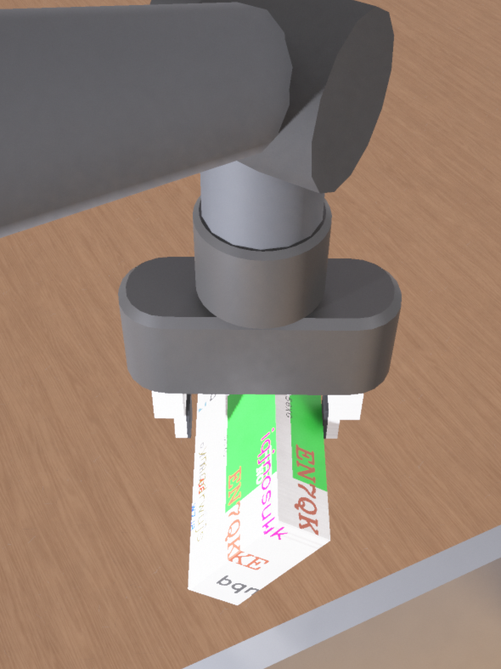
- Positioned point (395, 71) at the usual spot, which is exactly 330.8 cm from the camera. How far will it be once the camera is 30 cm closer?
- 300.8 cm
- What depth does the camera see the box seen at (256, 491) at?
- 44.5 cm
